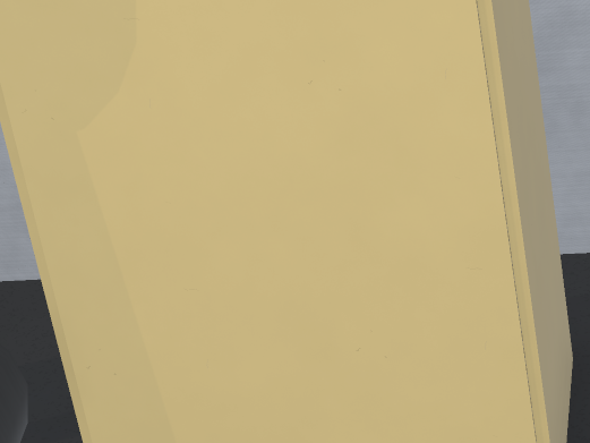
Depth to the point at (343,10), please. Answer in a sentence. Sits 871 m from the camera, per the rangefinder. Roughly 871mm. The 871 m figure must have the wrong number or unit.
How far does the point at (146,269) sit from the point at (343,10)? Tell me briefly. Somewhere around 189mm.
